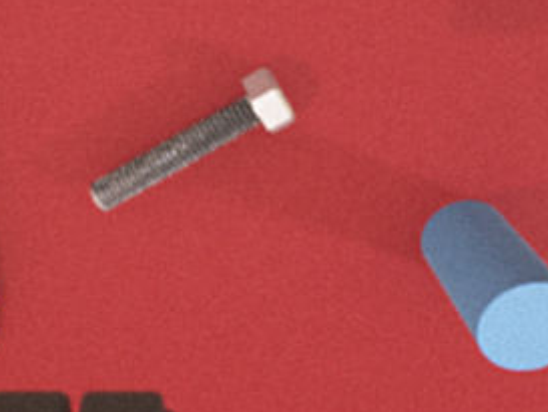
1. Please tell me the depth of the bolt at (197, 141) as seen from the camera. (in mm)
193 mm
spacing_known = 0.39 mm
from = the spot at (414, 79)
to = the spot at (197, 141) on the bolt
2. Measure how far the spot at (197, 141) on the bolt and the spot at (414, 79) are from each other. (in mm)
About 64 mm, going by the photo. Is 0.39 mm a typo?
